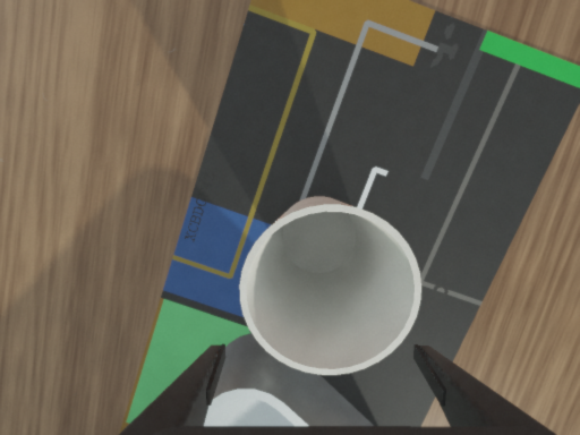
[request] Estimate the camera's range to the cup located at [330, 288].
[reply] 0.253m
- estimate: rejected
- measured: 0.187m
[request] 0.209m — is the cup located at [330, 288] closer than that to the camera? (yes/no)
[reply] yes
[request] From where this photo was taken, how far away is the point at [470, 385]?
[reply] 0.078m
